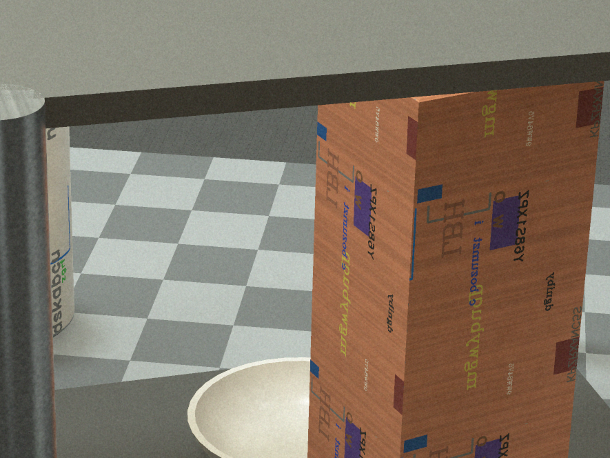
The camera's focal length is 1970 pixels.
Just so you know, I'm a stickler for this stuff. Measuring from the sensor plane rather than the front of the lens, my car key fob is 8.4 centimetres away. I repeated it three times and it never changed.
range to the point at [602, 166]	288.9 centimetres
